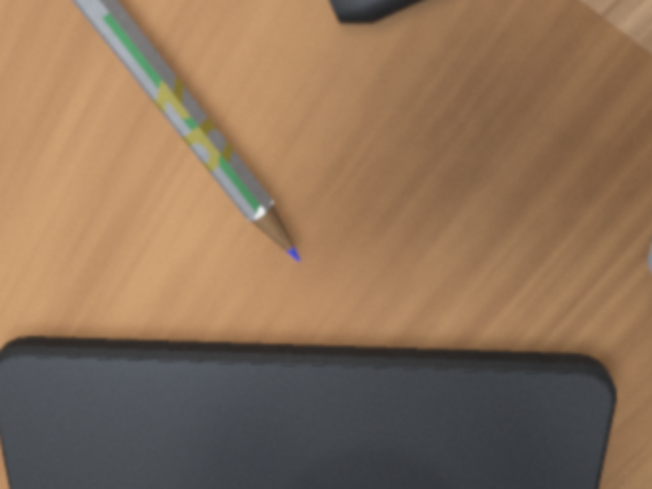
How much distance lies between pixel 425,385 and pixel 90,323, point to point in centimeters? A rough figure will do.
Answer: I get 8cm.
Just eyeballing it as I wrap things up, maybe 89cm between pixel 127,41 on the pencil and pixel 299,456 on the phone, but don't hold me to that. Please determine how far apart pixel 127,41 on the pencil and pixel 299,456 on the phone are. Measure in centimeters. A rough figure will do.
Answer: Looks like 10cm.
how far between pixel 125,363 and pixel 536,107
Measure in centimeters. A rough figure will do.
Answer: About 11cm, straight-line.
